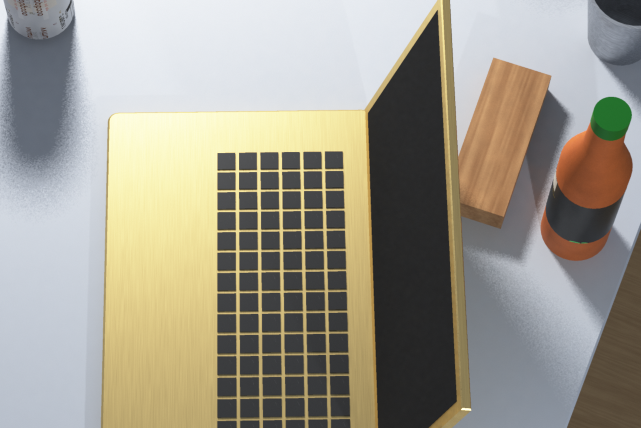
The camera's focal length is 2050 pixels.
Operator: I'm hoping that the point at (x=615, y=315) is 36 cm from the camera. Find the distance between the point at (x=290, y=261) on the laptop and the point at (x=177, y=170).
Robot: about 13 cm
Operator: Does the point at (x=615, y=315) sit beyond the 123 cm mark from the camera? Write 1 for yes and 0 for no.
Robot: 1
